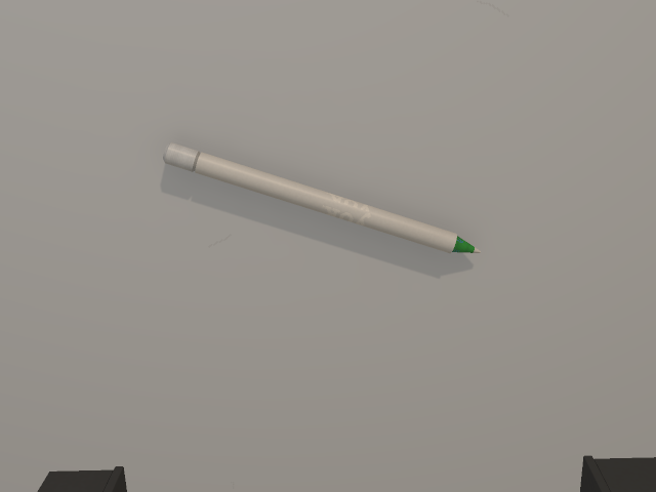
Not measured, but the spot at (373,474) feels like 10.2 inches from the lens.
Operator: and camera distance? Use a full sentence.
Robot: The depth of the spot at (373,474) is 12 inches.
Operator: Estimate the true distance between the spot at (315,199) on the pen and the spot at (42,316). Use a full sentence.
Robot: The segment joining the spot at (315,199) on the pen and the spot at (42,316) has a length of 4.5 inches.
